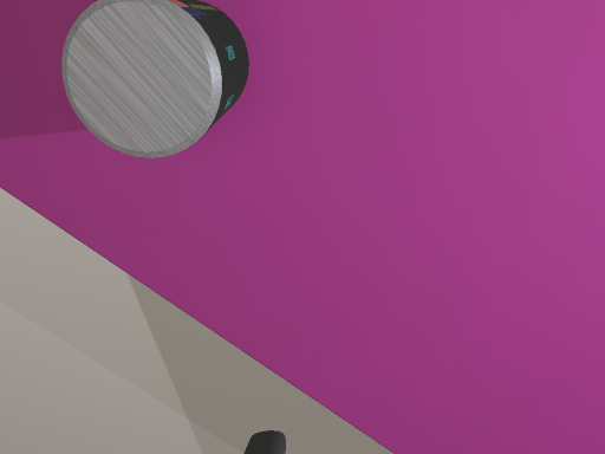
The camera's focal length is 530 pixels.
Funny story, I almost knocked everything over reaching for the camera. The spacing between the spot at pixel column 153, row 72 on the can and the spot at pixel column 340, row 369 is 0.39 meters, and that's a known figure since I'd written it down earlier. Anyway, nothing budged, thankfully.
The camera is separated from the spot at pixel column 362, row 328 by 0.57 meters.
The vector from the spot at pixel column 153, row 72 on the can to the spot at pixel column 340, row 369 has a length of 0.39 meters.
